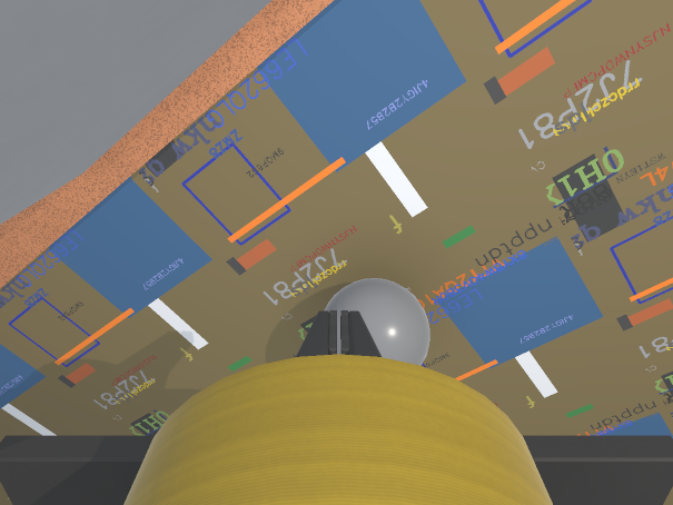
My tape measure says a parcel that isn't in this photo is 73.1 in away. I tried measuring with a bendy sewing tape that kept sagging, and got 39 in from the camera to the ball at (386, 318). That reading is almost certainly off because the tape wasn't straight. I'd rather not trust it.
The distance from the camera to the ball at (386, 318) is 8 in.
